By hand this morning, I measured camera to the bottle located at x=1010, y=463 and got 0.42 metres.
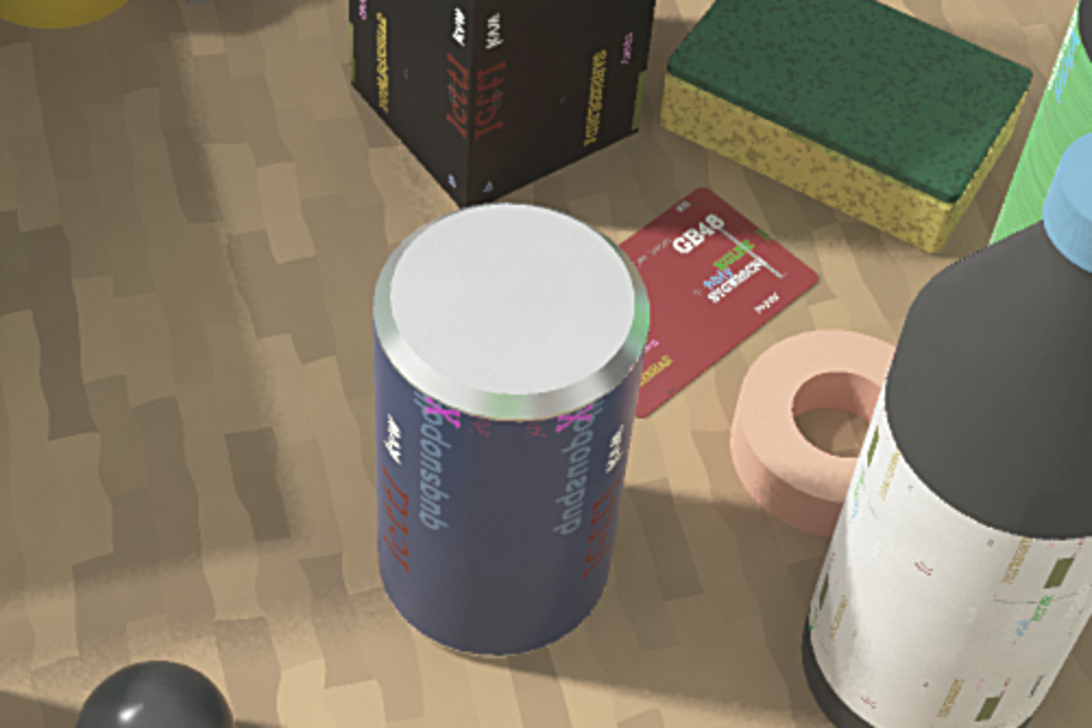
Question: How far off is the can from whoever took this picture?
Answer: 0.44 metres

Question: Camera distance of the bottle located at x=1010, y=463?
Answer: 0.42 metres

